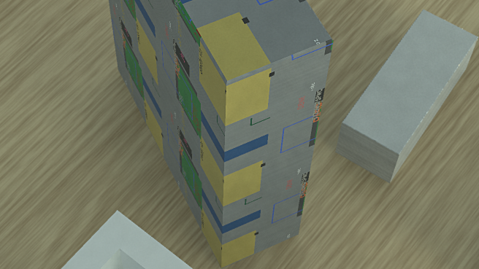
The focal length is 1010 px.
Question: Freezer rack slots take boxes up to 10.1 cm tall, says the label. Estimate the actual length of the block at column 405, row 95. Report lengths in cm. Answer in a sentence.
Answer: Along its longest axis, the block at column 405, row 95 measures 11.2 cm.

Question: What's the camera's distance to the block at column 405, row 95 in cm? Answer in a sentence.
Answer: The range from the camera to the block at column 405, row 95 is 63 cm.

